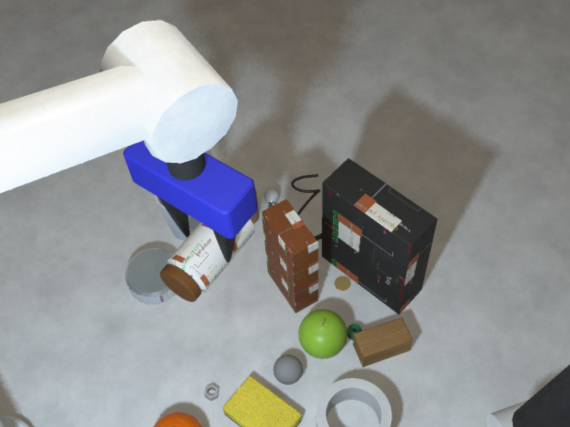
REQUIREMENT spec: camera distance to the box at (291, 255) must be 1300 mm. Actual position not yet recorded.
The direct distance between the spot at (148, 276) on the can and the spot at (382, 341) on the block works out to 370 mm.
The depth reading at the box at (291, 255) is 1120 mm.
